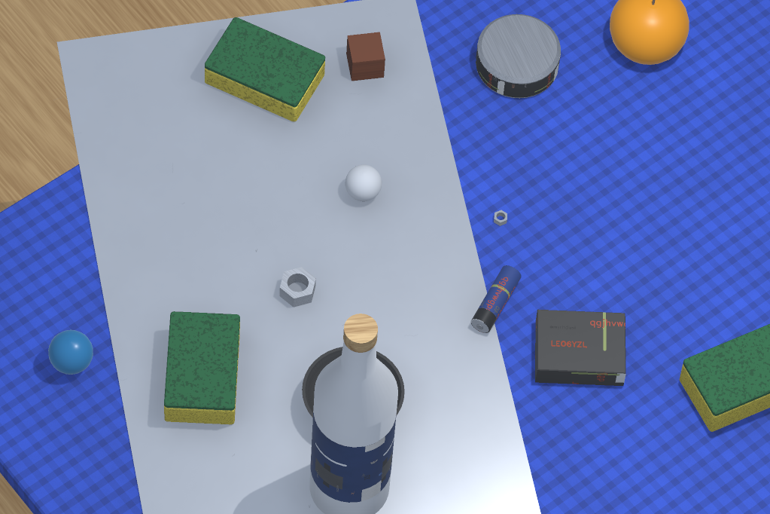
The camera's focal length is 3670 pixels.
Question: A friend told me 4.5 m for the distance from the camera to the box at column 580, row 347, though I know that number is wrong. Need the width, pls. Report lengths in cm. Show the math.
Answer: Depth ≈ 355.3 cm
Opposite edges: (535, 345), (624, 349)
Size in the image = sqrt((624 - 535)^2 + (349 - 345)^2) = 89 px
Physical size = depth * size in the image / focal length = 355.3 * 89 / 3670 = 8.6 cm
